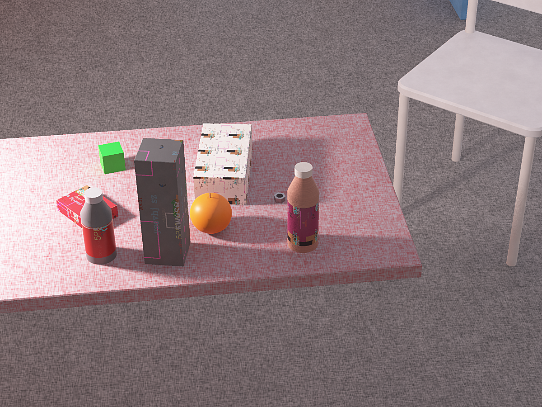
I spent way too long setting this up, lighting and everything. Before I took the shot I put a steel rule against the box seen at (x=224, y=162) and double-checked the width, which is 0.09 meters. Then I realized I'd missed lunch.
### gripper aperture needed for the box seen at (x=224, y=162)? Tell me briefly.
0.09 meters wide.

